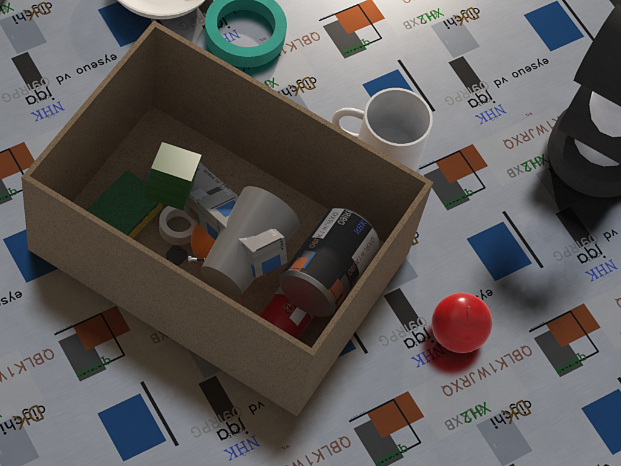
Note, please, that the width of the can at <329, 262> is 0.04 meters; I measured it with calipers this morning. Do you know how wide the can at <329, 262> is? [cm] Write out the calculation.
True size ≈ 4.0 cm (given)
So the width is 4.0 cm.
